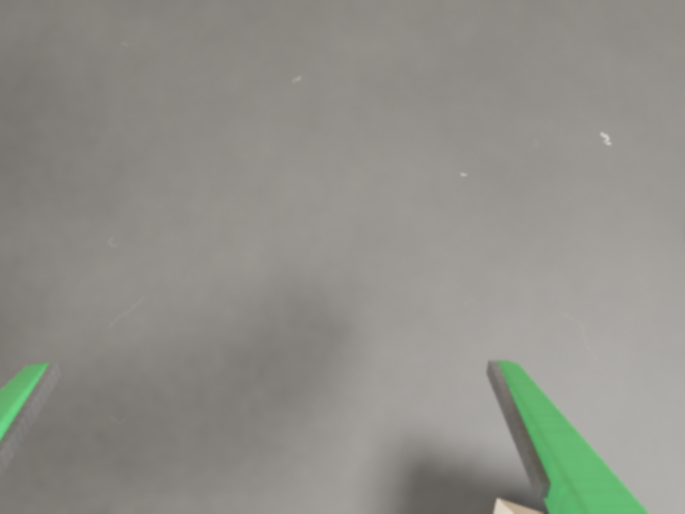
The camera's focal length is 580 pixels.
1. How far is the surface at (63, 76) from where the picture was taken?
About 242 millimetres.
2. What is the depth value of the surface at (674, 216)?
About 216 millimetres.
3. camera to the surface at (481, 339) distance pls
About 210 millimetres.
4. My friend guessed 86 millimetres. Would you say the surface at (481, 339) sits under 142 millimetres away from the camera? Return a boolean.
False
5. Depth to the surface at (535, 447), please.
About 116 millimetres.
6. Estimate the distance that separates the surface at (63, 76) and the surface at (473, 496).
About 232 millimetres.
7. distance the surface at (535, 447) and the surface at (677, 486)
About 115 millimetres.
